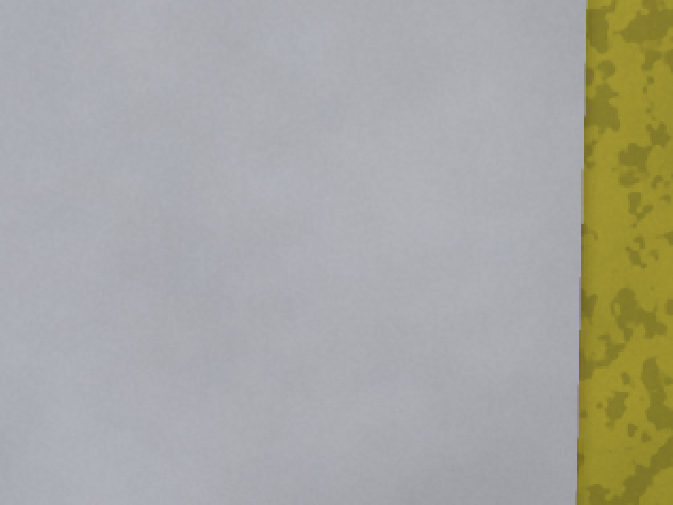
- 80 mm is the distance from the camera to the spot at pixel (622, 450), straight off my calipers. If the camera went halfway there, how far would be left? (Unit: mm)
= 40
